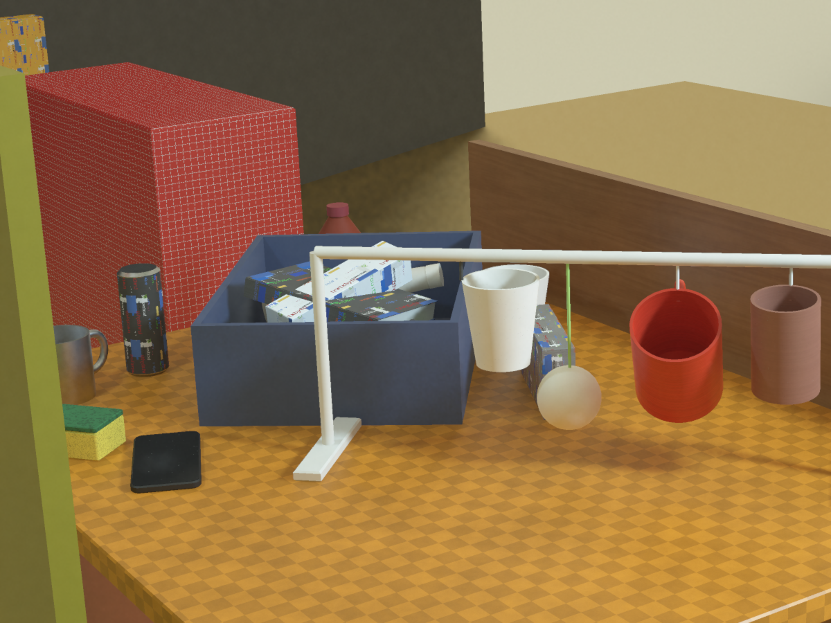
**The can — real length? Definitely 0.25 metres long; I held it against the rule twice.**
0.25 metres.

